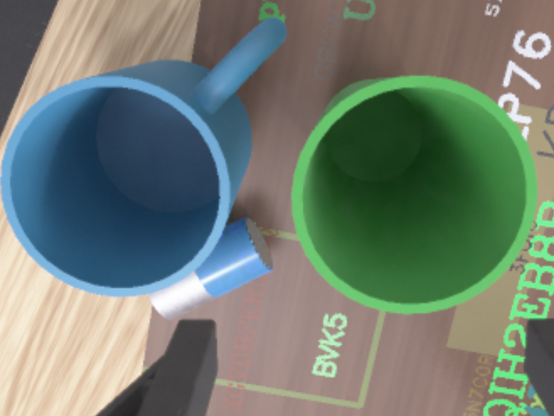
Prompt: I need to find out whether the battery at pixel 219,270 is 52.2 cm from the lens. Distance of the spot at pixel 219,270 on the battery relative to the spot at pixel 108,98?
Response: Roughly 8.7 cm.

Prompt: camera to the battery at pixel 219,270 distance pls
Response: Roughly 27.5 cm.

